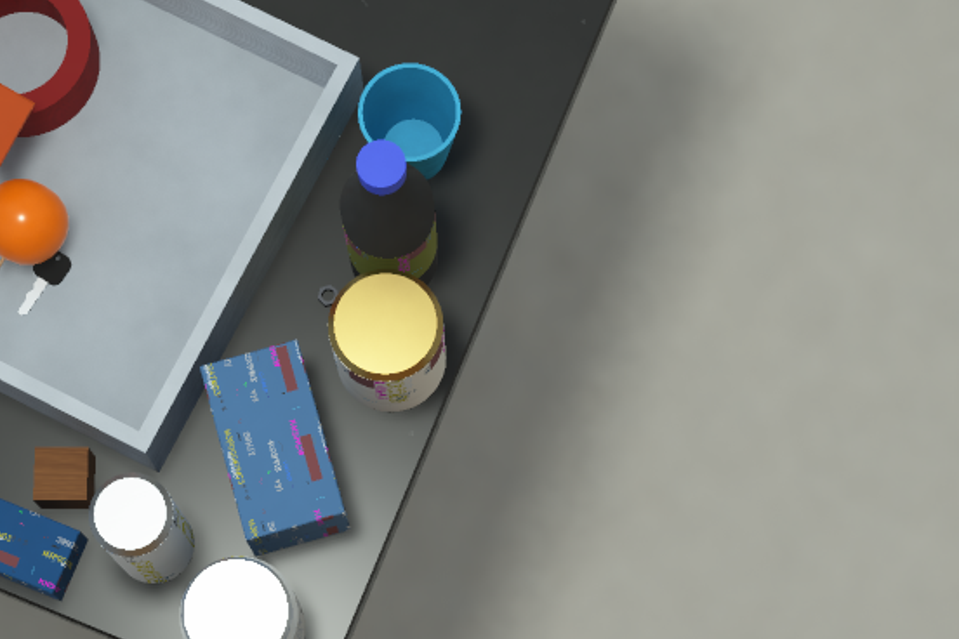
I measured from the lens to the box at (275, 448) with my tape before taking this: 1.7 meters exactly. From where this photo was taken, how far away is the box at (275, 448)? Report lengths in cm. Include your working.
Depth = 170.0 cm (your figure)
So the depth is 170.0 cm.
